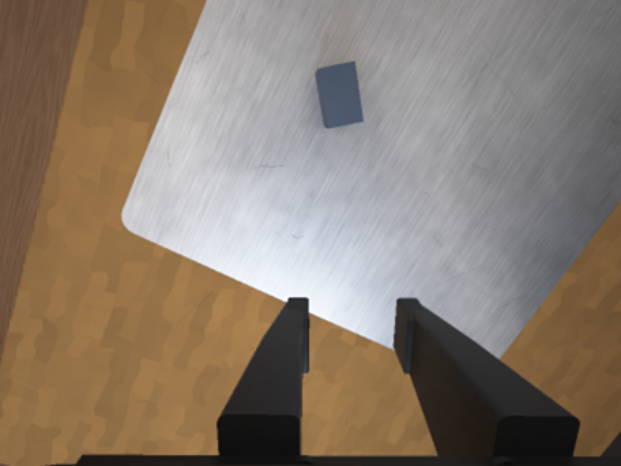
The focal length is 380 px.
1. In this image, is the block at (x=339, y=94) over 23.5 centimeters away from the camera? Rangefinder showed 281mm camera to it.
yes
